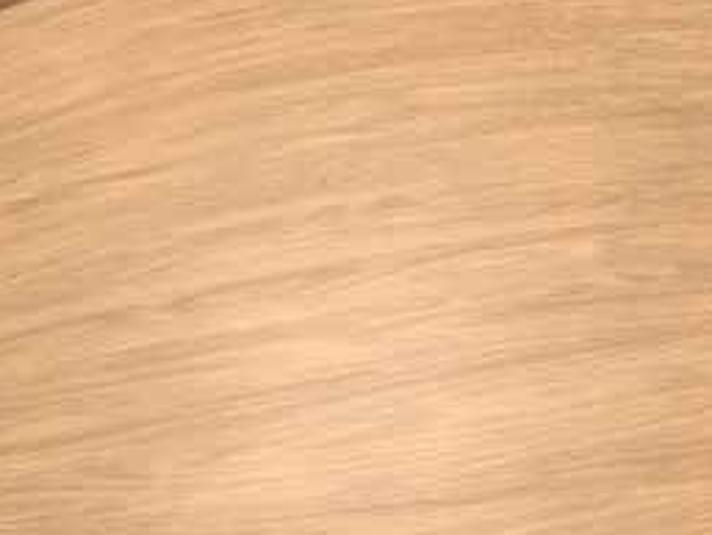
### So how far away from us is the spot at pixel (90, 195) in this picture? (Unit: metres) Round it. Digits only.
0.33

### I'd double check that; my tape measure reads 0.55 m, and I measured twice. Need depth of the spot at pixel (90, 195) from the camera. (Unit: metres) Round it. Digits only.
0.55

